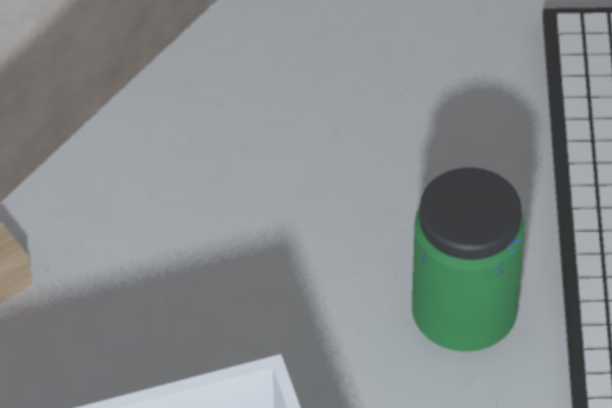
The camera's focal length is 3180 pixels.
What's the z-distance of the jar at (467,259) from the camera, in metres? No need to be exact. 2 metres.
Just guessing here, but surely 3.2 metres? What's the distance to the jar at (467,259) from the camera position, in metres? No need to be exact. 2 metres.
